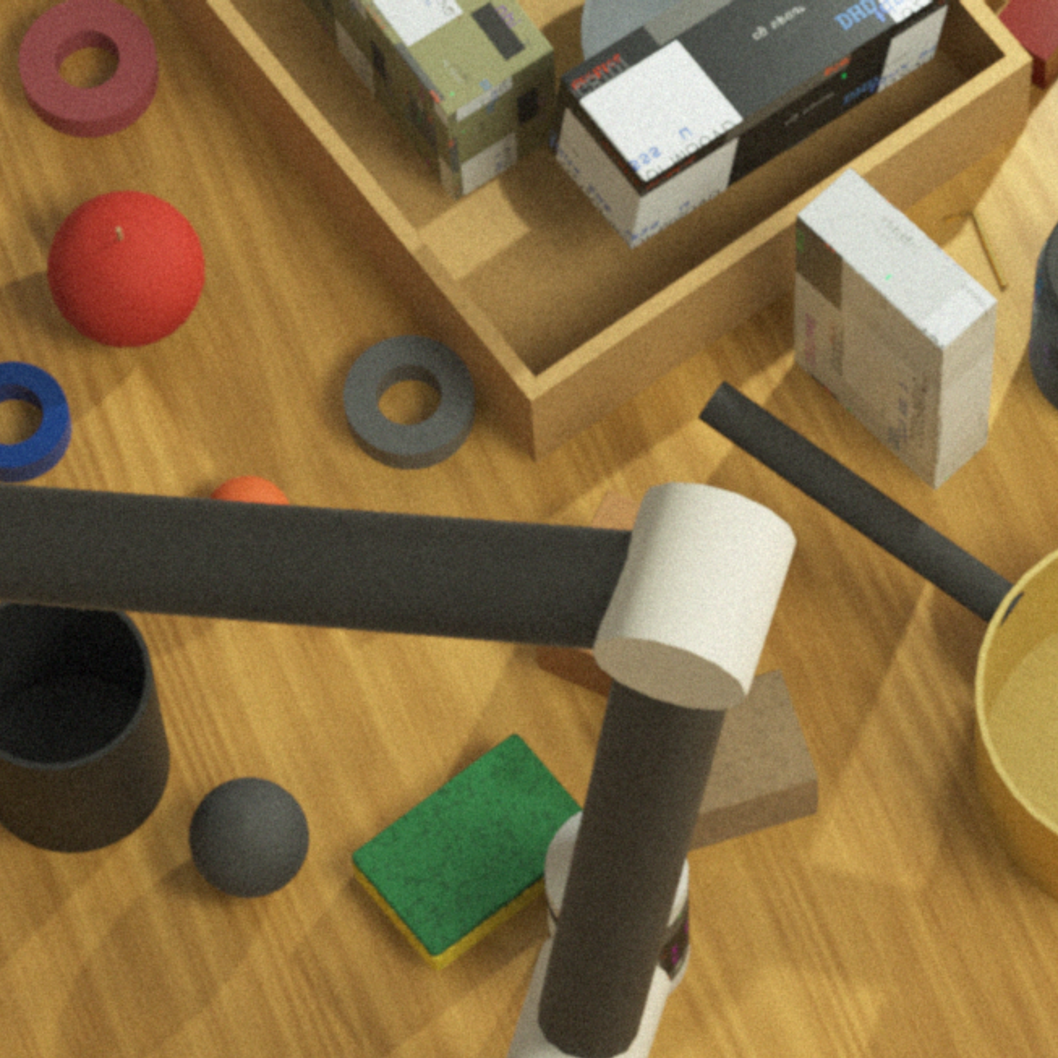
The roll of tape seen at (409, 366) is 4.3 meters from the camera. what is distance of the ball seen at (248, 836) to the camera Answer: The ball seen at (248, 836) has a depth from the camera of 4.14 meters.
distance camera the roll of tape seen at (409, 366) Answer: The camera is separated from the roll of tape seen at (409, 366) by 4.3 meters.
